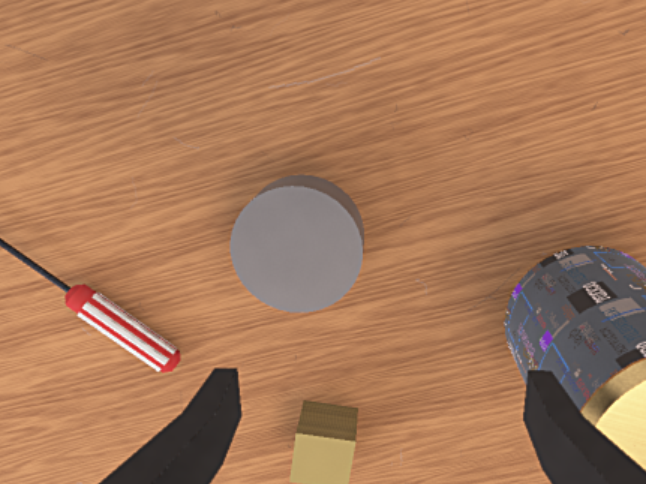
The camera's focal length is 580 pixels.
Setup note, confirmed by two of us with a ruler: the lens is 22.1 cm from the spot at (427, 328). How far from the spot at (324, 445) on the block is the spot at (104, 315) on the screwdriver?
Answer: 9.5 cm
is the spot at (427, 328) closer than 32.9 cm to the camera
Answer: yes
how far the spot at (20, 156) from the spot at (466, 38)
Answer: 16 cm
